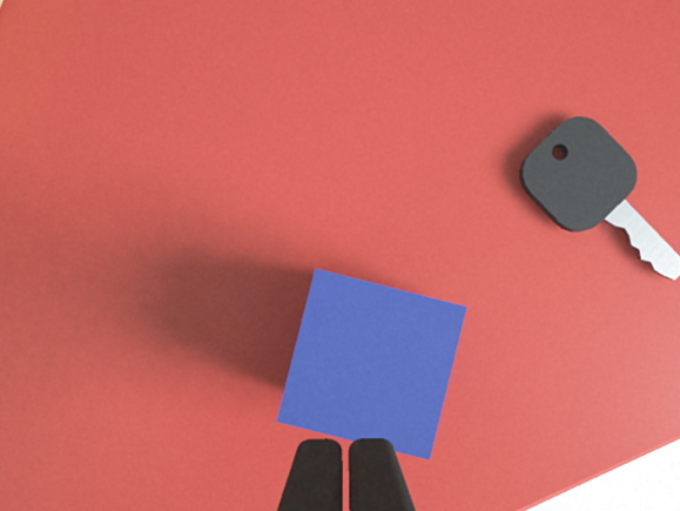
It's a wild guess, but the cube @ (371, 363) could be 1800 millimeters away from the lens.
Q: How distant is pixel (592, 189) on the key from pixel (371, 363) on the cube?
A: about 72 millimeters
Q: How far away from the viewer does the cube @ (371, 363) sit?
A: about 113 millimeters
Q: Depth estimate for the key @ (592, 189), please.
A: about 143 millimeters
